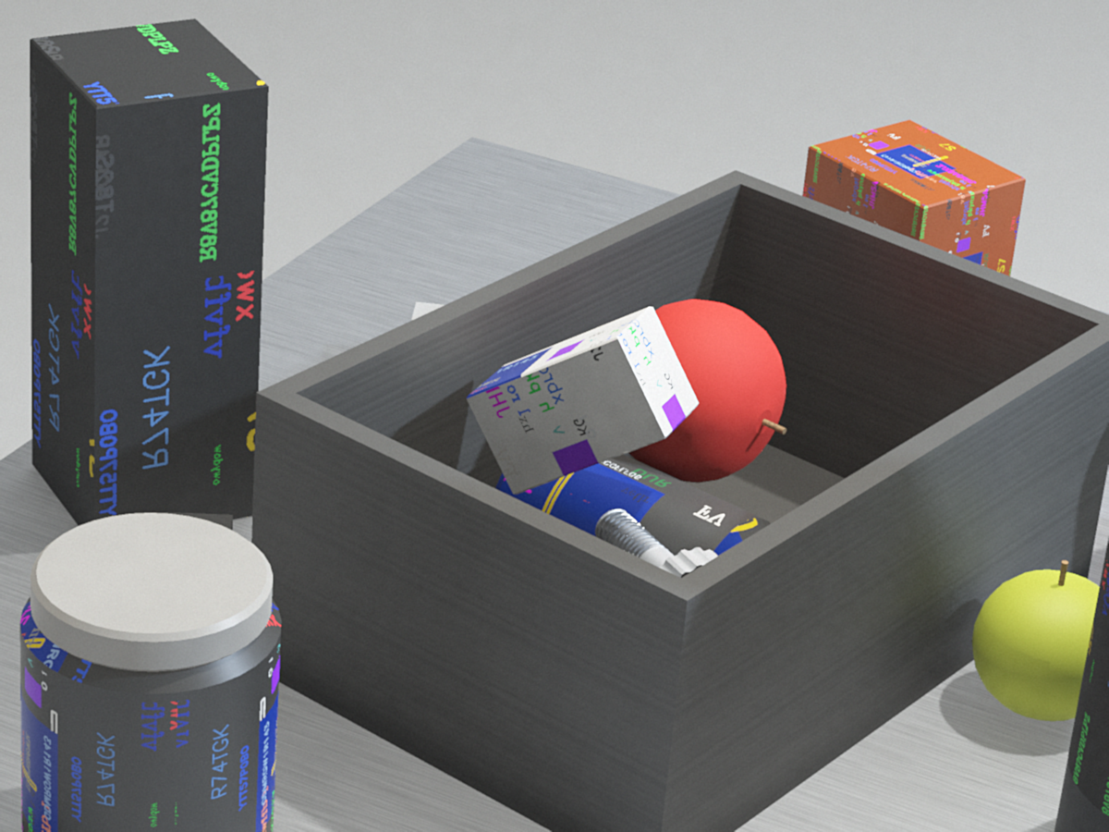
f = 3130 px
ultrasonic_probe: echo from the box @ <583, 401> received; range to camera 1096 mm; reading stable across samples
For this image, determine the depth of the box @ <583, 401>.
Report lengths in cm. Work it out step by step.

Depth ≈ 109.6 cm (your figure)
Answer: 109.6 cm
